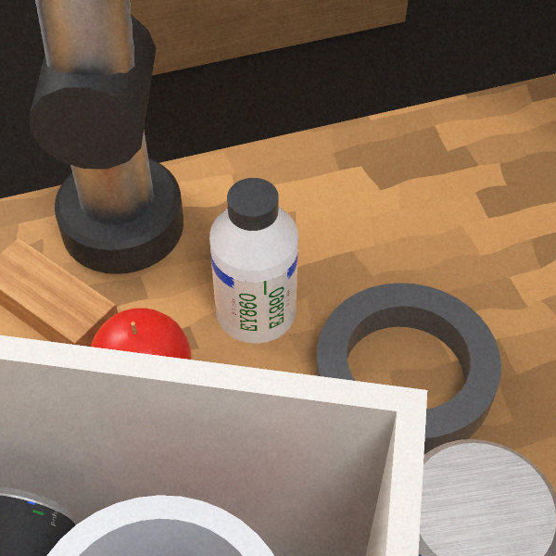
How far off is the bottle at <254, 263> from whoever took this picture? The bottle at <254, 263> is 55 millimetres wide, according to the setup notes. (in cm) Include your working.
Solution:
Real size = 5.5 cm (as stated)
Opposite edges: (211, 260), (296, 260)
Size in pixels = 296 - 211 = 85 px
Focal length ≈ 950 px
Depth = focal length * real size / size in pixels = 950 * 5.5 / 85 = 61.5 cm
